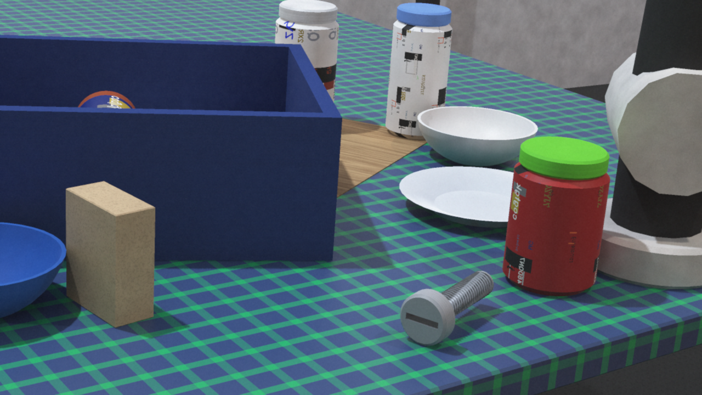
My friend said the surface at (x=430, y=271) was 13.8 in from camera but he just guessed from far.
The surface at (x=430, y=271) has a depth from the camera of 39.3 in.
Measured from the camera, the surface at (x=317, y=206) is 38.7 in away.
